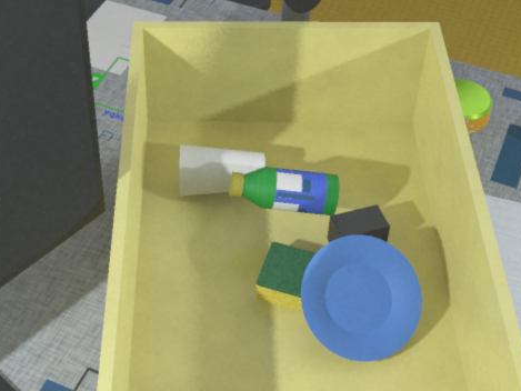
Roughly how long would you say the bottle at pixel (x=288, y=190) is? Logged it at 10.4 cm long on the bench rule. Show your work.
Real span: about 10.4 cm (from the question)
There's nothing to calculate: the length is 10.4 cm.
